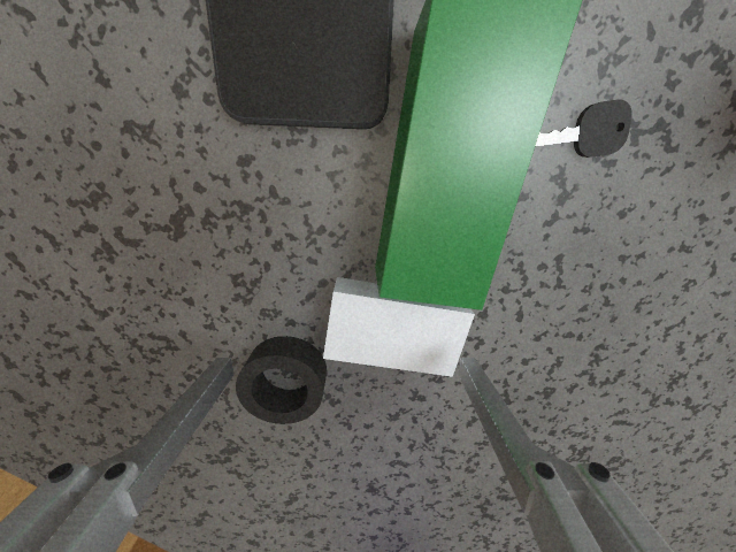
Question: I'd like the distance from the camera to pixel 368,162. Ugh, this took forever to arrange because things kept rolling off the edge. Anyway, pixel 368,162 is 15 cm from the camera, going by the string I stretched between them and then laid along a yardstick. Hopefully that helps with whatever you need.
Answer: 15 cm

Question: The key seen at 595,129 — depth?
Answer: 14 cm

